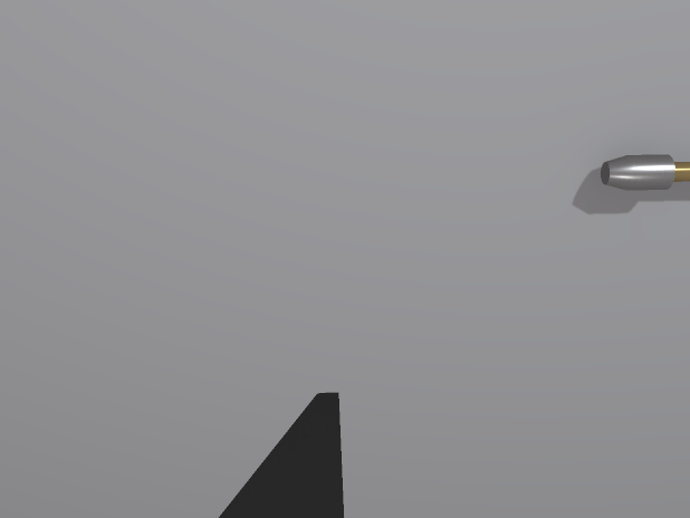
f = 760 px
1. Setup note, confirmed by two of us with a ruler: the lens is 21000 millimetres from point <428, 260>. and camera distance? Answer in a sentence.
Roughly 271 millimetres. The 21000 millimetres figure must have the wrong number or unit.
